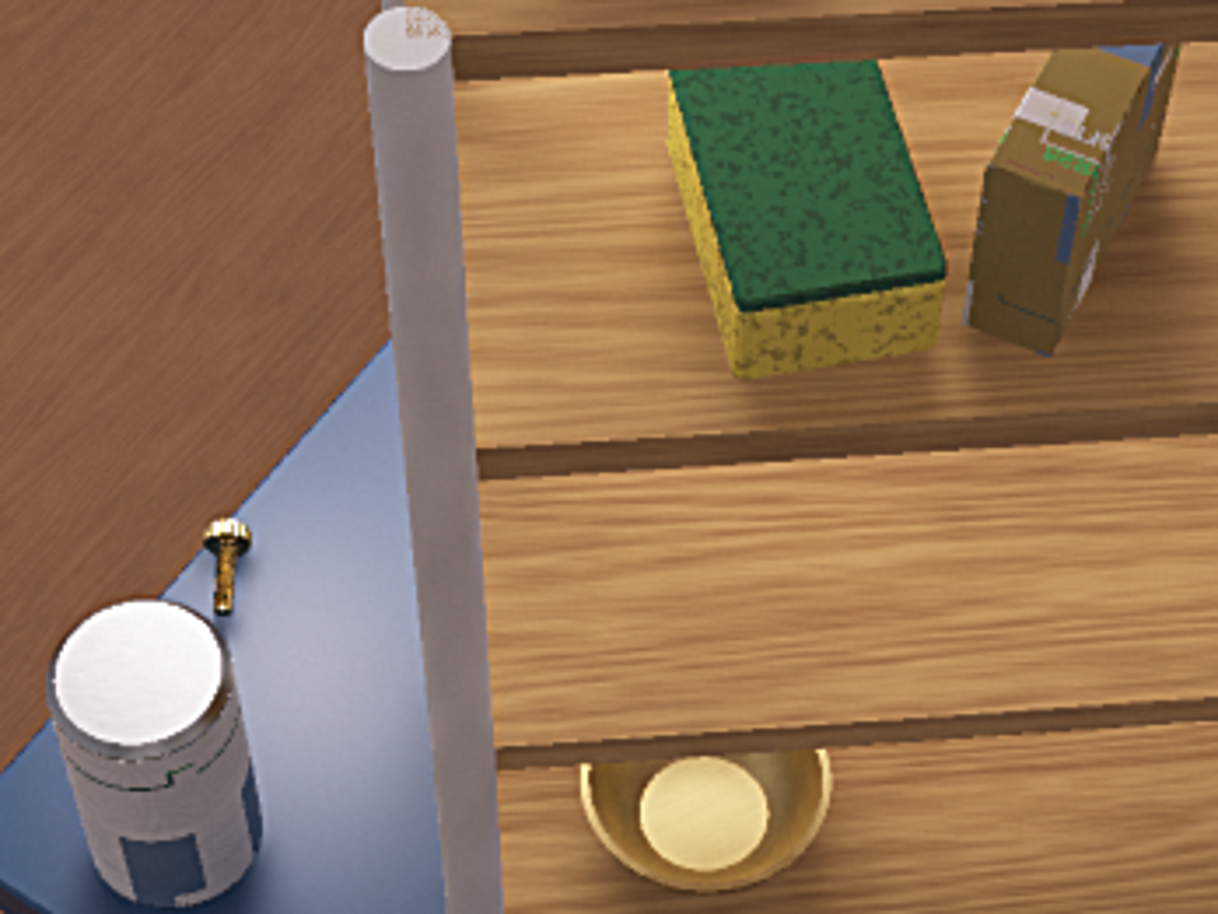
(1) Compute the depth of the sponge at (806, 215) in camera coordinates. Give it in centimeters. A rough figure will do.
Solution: 86 cm
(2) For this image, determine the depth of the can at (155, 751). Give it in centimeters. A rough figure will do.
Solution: 106 cm
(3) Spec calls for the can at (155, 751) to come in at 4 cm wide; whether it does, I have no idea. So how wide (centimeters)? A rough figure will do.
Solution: 6 cm
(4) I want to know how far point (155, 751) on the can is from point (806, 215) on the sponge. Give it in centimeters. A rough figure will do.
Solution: 35 cm
